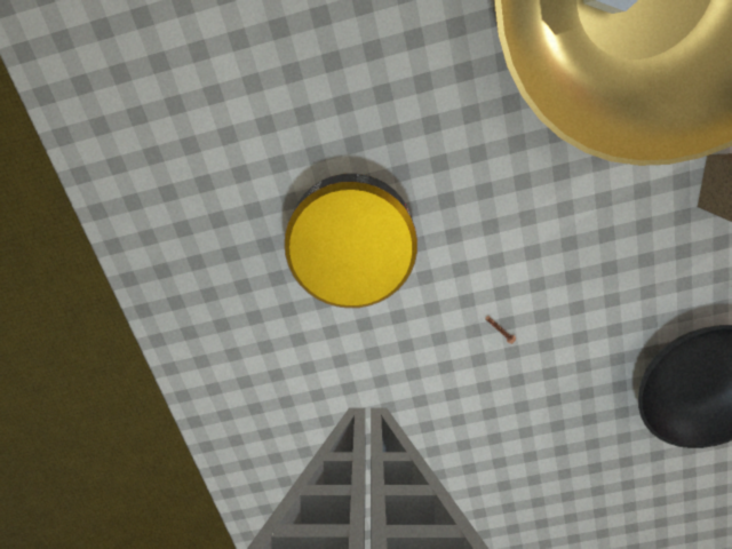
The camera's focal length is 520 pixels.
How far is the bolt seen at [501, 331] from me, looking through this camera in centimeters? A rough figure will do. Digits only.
38
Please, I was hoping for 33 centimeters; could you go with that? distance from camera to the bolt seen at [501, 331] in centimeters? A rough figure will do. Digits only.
38
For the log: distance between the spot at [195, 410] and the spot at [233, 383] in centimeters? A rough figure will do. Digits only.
4
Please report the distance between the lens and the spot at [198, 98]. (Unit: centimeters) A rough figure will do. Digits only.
33
